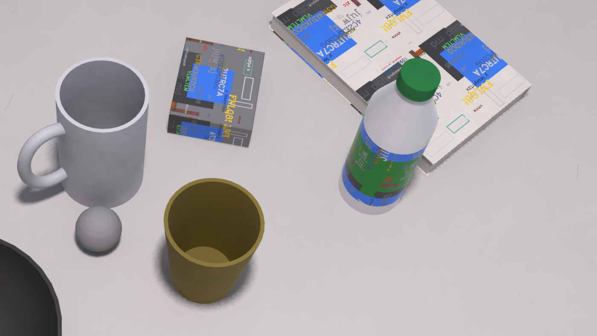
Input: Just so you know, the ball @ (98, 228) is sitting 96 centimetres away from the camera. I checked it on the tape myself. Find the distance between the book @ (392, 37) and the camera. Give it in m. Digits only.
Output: 1.17
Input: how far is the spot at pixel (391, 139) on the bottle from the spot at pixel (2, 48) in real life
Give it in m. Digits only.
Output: 0.453
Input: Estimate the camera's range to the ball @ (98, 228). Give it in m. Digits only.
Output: 0.96
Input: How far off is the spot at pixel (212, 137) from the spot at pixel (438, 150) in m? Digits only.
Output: 0.247
